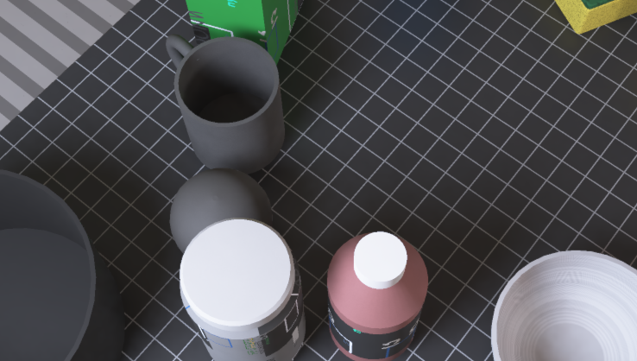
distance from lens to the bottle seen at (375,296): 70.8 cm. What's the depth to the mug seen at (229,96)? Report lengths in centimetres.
95.4 cm
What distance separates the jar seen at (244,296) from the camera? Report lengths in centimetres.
68.6 cm
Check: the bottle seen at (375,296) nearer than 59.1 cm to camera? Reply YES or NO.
NO
